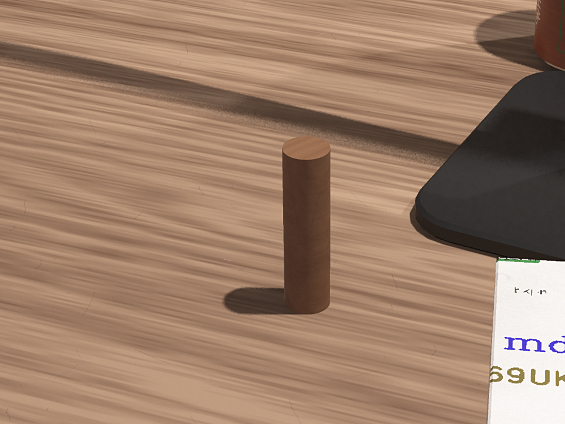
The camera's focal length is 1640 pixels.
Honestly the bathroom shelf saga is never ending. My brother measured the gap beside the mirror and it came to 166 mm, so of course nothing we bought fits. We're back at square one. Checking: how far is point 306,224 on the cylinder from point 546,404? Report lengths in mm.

approx. 196 mm

